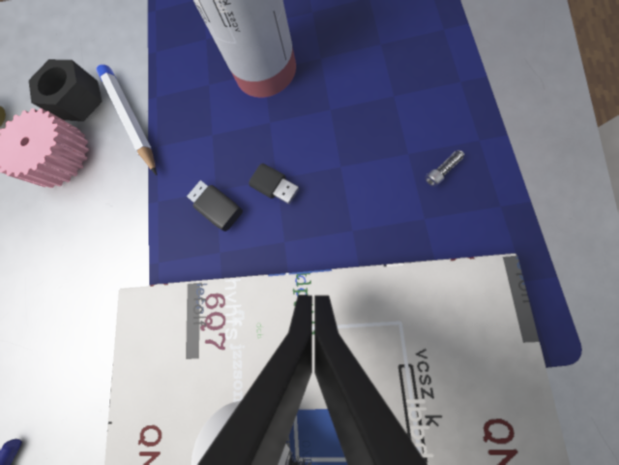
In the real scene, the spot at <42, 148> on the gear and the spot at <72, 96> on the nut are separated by 4.6 centimetres, point to point.
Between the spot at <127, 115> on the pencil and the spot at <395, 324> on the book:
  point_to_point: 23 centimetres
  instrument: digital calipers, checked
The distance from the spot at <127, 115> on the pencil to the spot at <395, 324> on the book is 23 centimetres.
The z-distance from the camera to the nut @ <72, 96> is 18.5 centimetres.
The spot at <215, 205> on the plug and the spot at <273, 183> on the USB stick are 4 centimetres apart.
